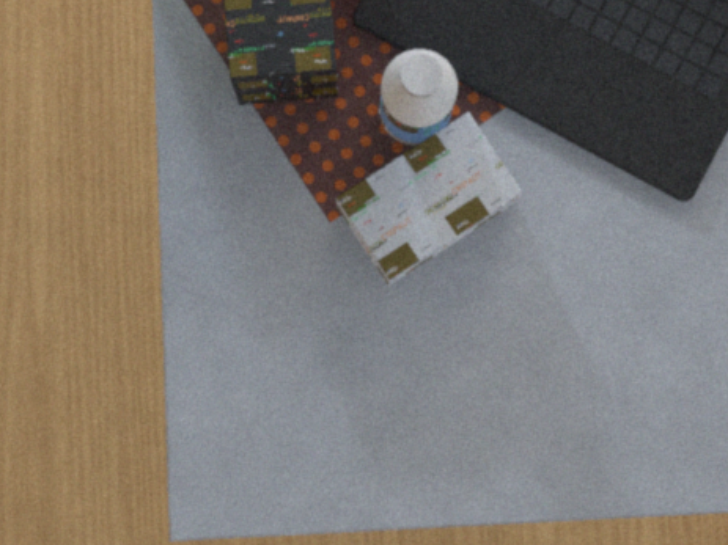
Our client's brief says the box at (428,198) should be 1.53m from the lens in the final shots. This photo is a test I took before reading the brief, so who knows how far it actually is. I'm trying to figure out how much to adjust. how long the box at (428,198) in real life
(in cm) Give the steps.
Distance from the camera ≈ 149.7 cm
Edges: (360, 243), (495, 154)
Span in the image = √((495 - 360)² + (243 - 154)²) = 162 px
Focal length ≈ 1980 px
Real span = distance from the camera · span in the image / focal length = 149.7 · 162 / 1980 = 12.2 cm
